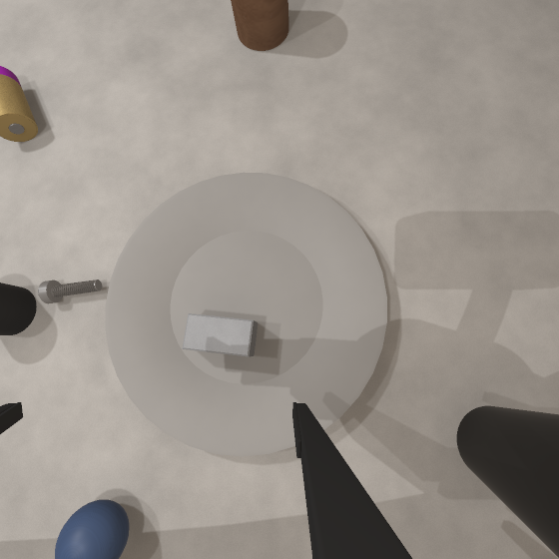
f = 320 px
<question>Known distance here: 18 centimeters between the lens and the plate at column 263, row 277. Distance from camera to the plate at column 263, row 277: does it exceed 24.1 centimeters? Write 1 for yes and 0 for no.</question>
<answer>0</answer>
